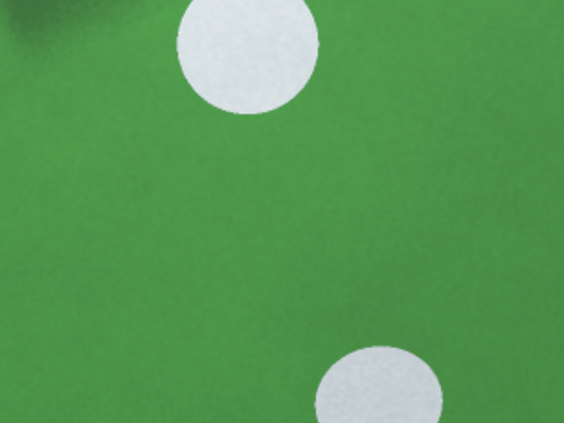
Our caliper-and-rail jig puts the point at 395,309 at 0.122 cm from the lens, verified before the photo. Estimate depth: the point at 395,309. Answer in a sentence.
I think there's been a mix-up: it looks like 0.122 meters, not 0.122 cm.
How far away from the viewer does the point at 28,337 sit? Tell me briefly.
Approximately 0.122 meters.
